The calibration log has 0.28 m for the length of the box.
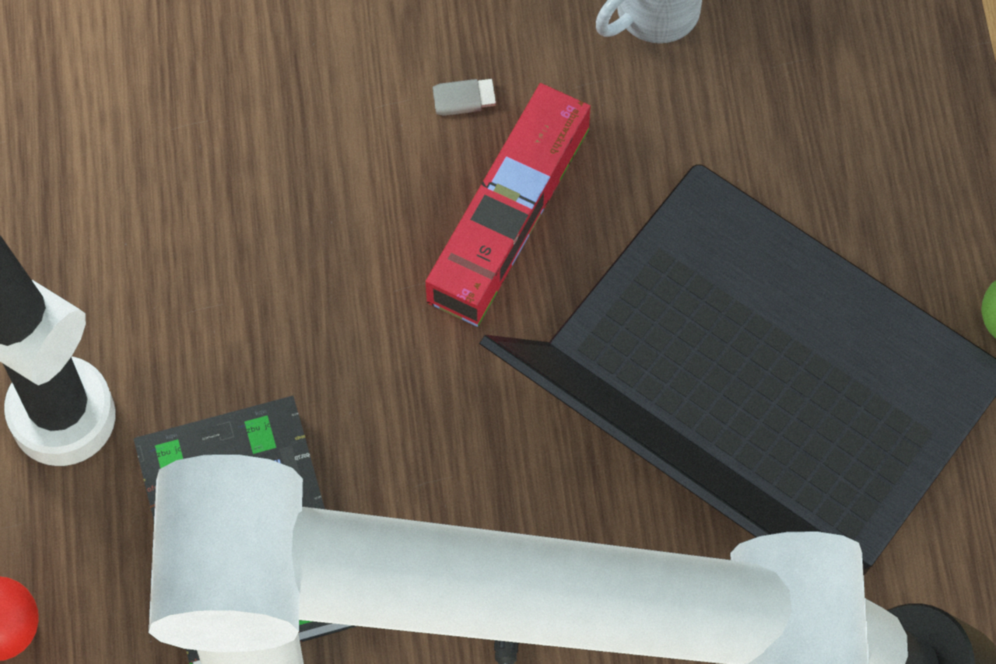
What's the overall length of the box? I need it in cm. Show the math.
Real span = 28.0 cm (from the question)
There's nothing to calculate: the length is 28.0 cm.
